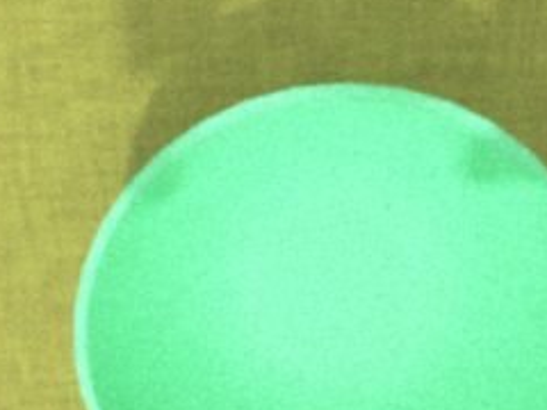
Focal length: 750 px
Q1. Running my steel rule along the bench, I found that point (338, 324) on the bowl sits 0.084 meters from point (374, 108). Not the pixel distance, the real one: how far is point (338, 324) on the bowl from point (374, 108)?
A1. 0.084 meters

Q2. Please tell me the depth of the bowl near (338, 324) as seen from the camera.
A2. 0.254 meters

